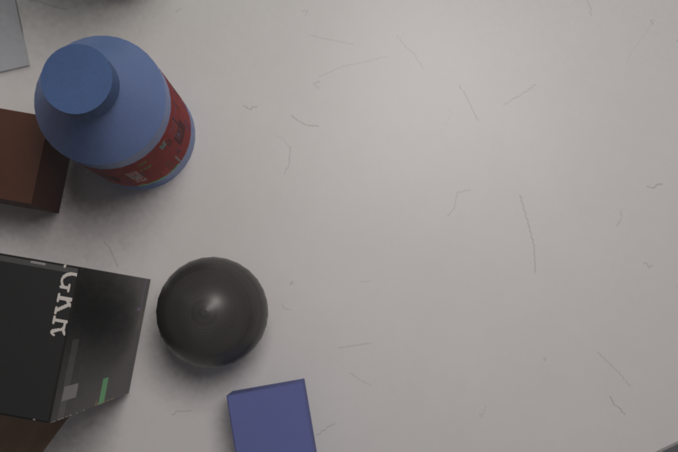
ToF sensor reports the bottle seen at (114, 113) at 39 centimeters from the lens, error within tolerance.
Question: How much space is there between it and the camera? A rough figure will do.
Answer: The camera is 39 centimeters from the bottle seen at (114, 113).

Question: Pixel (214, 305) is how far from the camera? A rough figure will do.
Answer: It's 43 centimeters away.

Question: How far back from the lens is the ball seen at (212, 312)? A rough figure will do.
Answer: The depth is 43 centimeters.

